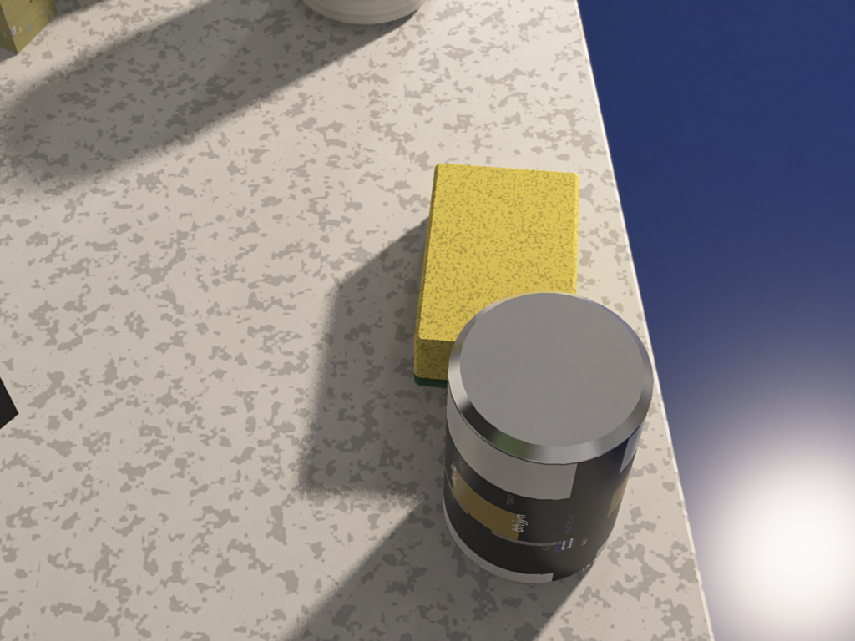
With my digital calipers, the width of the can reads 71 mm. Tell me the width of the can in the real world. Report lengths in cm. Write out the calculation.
Real size = 7.1 cm (as stated)
No estimate is needed, so the answer is 7.1 cm.
